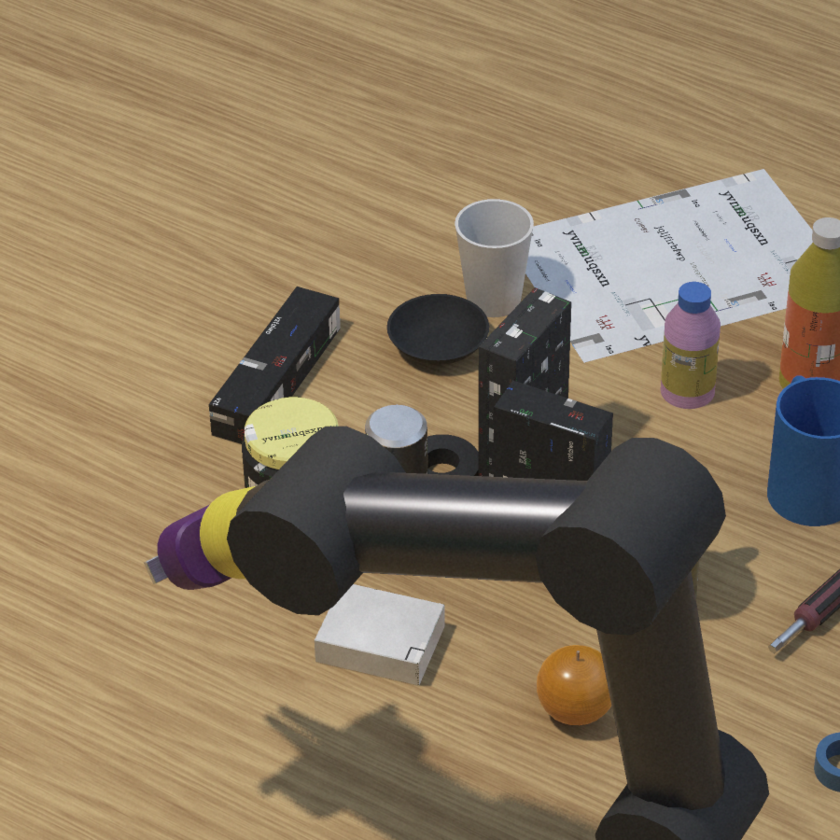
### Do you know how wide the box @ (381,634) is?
The physical width of the box @ (381,634) comes out to 0.3 ft.

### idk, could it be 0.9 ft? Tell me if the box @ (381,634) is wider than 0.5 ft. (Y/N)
N

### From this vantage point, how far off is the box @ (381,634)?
Along the camera's viewing axis, the box @ (381,634) is 7.2 ft out.

